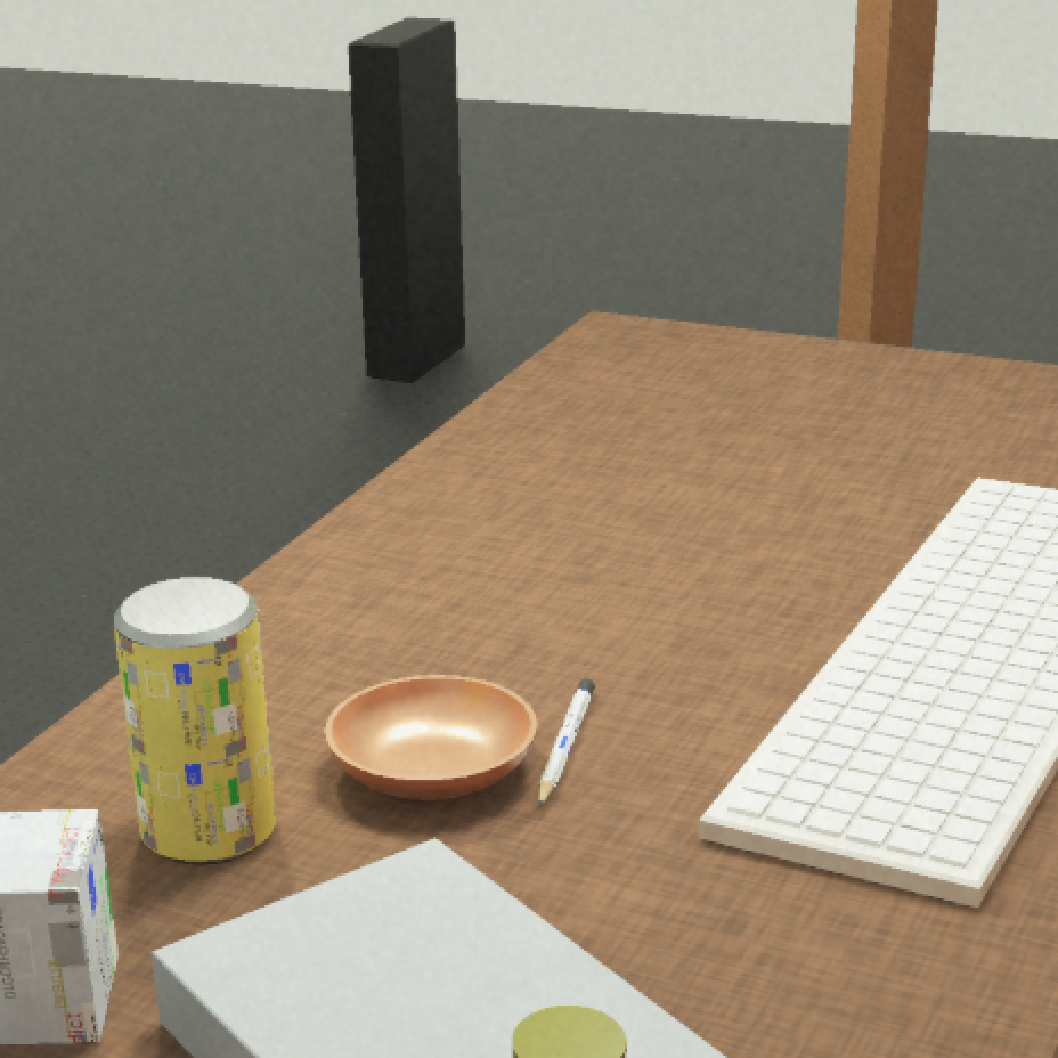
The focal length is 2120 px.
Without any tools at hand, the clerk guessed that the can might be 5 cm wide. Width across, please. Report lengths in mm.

63 millimetres

